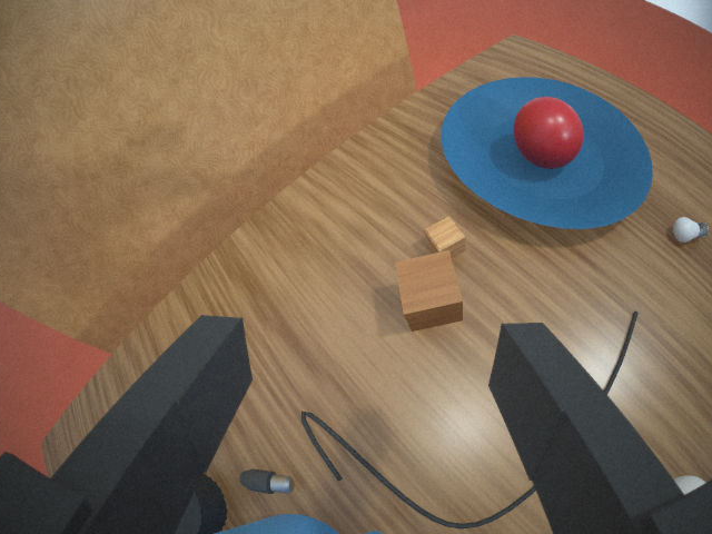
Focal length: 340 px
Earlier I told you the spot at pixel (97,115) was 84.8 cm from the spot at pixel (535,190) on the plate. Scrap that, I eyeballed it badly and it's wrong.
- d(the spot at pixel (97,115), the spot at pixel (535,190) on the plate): 51.1 cm.
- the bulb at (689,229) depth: 16.1 cm.
